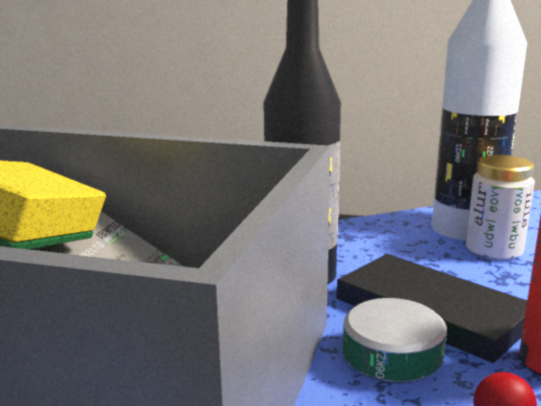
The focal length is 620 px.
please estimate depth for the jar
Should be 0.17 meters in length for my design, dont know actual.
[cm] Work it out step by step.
Physical size: about 11.8 cm
Endpoints: (492, 260), (507, 156)
Size in the image = sqrt((507 - 492)^2 + (260 - 156)^2) = 105 px
Depth = focal length * physical size / size in the image = 620 * 11.8 / 105 = 69.7 cm
